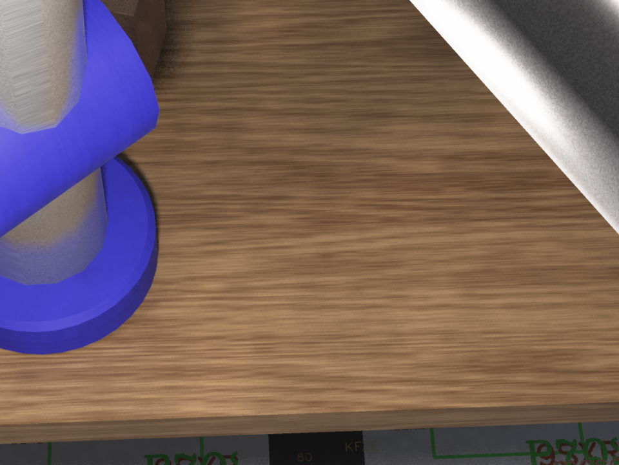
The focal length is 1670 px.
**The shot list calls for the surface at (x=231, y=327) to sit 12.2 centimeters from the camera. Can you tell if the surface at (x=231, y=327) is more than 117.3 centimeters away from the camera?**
no

